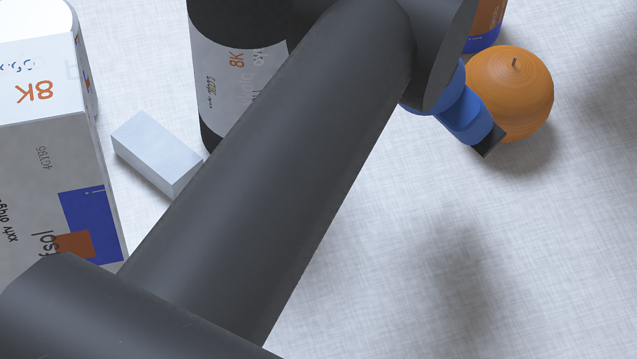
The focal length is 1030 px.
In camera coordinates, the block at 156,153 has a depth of 828 mm.
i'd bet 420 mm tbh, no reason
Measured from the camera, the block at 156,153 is 828 mm away.
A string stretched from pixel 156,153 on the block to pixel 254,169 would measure 439 mm.
